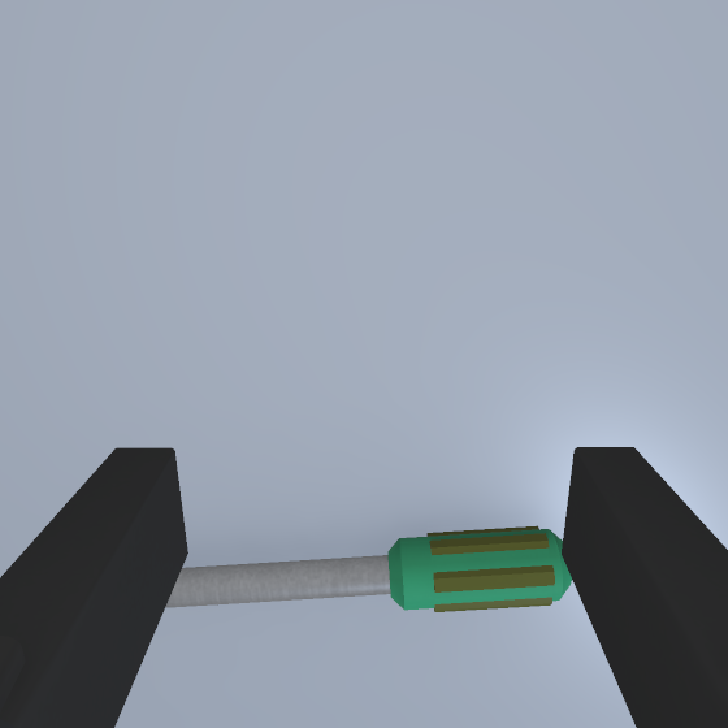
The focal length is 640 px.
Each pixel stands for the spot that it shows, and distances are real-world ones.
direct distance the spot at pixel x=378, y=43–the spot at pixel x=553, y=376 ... 78 millimeters
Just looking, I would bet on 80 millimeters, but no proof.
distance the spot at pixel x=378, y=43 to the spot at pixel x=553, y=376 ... 78 millimeters
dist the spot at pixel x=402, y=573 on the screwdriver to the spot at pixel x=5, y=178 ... 118 millimeters
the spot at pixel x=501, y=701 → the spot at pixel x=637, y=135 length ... 152 millimeters
